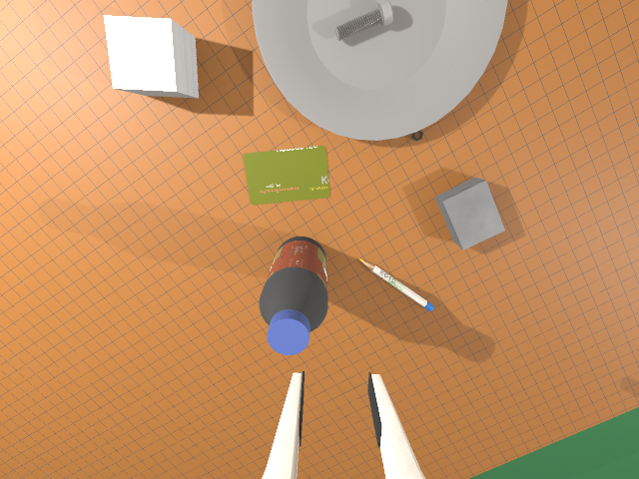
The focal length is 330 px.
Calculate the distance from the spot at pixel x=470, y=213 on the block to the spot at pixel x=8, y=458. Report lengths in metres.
Estimated: 0.695 m.
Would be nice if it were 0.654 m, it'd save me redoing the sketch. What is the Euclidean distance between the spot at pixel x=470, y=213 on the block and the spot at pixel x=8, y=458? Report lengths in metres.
I'd say 0.695 m.
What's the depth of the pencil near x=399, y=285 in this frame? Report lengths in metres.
About 0.379 m.
